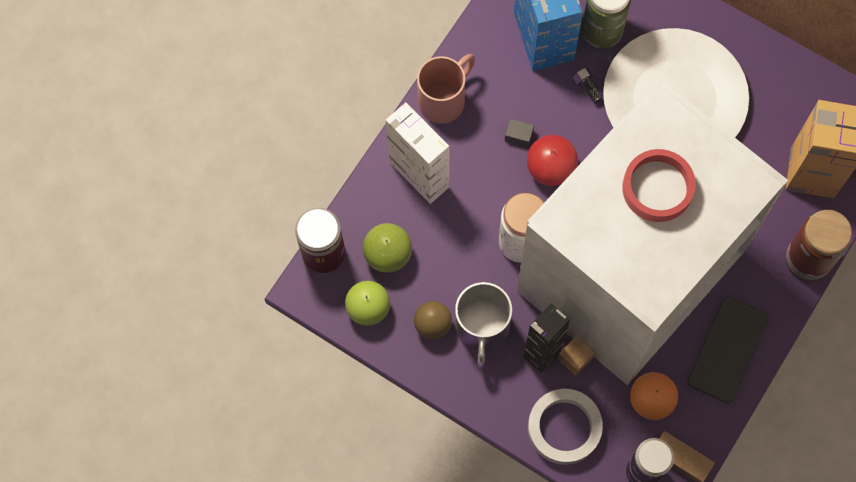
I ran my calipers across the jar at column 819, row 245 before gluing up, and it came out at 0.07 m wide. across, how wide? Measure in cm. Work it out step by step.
Actual size ≈ 7.0 cm, as given
There's nothing to calculate: the width is 7.0 cm.
